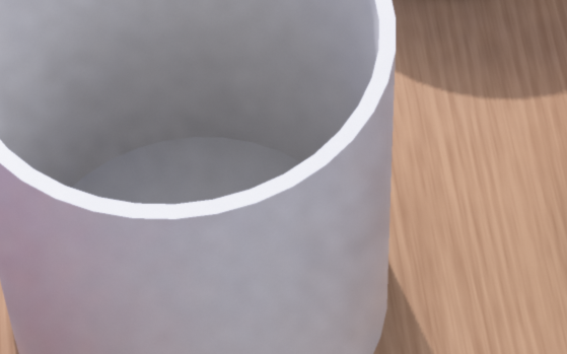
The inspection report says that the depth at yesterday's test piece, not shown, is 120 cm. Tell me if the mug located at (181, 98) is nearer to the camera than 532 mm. yep
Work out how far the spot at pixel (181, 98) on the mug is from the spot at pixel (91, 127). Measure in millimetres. 21 mm
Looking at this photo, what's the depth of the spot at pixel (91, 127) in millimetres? 456 mm
